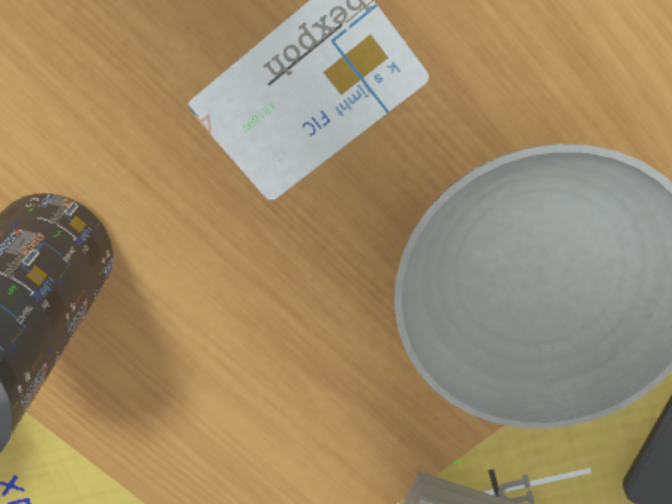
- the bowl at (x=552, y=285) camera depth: 39.4 cm
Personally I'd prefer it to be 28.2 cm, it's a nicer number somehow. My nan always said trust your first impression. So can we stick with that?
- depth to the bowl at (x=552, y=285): 39.4 cm
